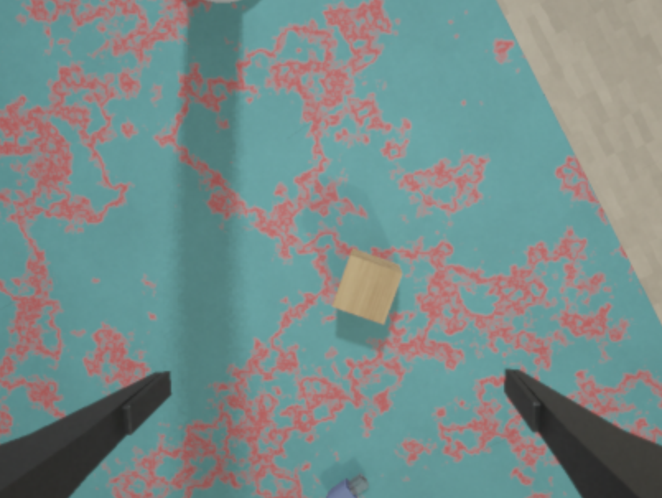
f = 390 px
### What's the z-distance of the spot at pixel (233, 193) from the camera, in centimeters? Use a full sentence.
In camera coordinates, the spot at pixel (233, 193) has a depth of 34.5 centimetres.

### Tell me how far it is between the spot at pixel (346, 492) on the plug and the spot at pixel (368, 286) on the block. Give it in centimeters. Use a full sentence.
The segment joining the spot at pixel (346, 492) on the plug and the spot at pixel (368, 286) on the block has a length of 19.7 centimetres.

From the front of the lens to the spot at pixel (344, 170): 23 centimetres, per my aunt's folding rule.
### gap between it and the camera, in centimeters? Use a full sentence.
The camera is separated from the spot at pixel (344, 170) by 23 centimetres.

